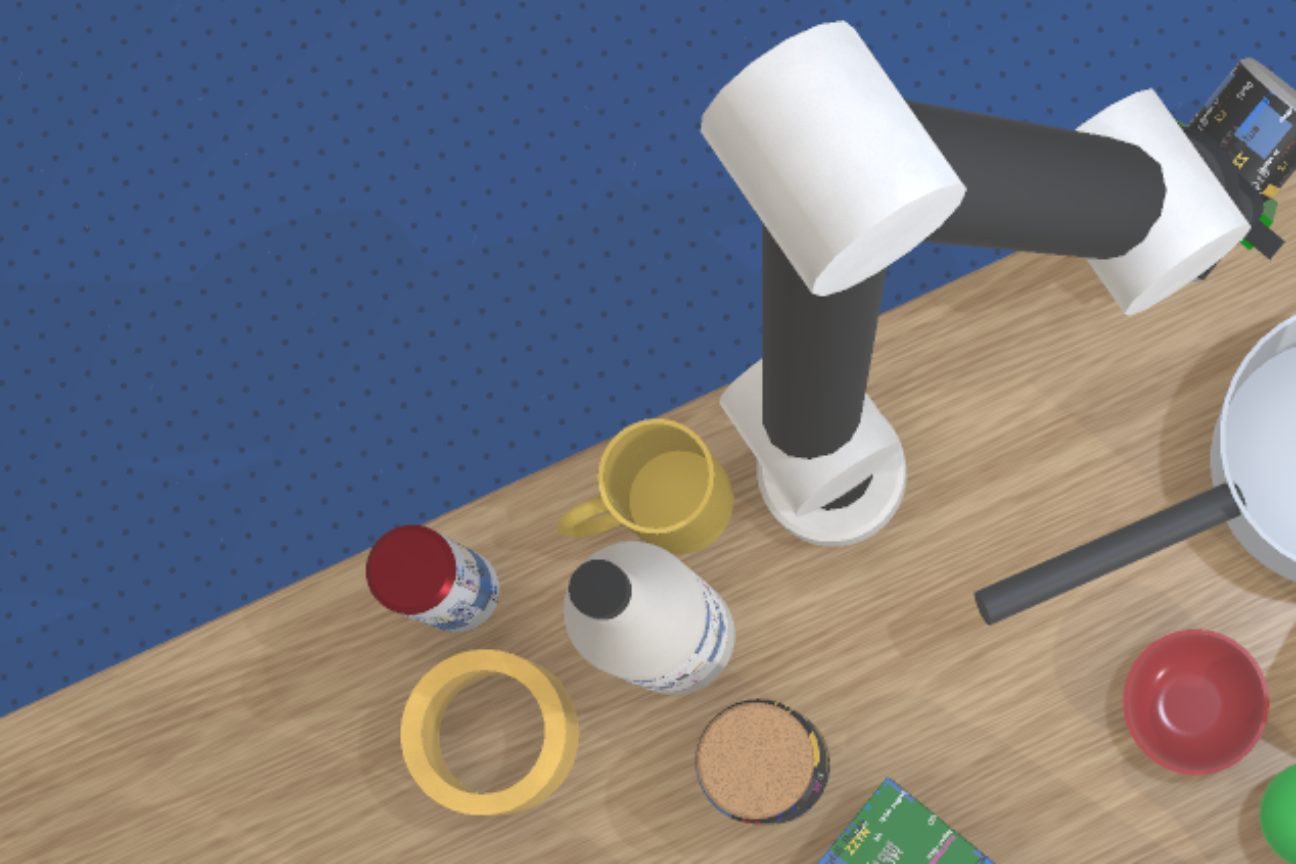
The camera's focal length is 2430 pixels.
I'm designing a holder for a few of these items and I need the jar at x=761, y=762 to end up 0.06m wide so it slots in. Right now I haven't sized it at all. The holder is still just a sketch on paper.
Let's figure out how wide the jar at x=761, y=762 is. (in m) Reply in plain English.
The jar at x=761, y=762: about 0.08m.
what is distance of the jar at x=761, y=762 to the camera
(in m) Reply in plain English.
1.42m.
